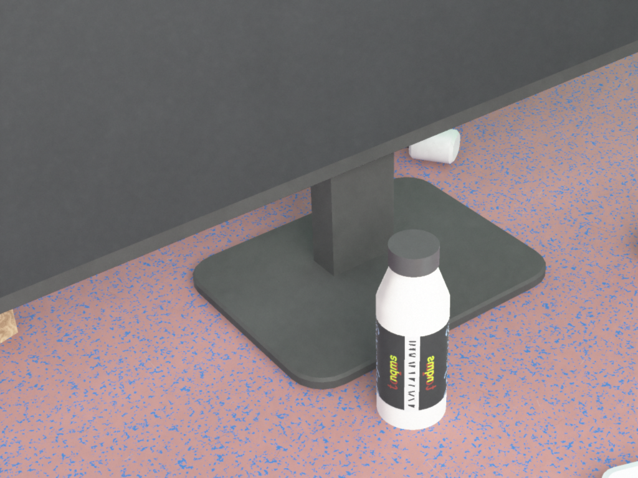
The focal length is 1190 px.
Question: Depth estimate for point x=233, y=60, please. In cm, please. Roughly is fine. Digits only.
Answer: 70

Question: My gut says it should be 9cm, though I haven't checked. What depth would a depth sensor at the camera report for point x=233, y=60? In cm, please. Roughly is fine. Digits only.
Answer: 70

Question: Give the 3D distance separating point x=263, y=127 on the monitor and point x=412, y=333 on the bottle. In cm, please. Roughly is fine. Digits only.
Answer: 16

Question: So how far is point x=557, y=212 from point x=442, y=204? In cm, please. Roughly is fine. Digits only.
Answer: 9

